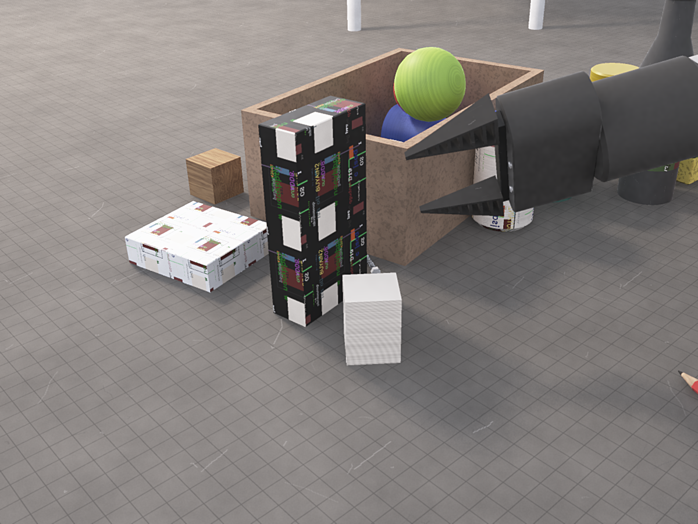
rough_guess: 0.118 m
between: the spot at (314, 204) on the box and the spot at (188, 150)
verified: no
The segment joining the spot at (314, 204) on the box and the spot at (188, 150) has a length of 0.462 m.
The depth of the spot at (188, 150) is 1.014 m.
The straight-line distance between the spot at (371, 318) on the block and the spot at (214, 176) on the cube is 0.348 m.
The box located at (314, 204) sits 0.605 m from the camera.
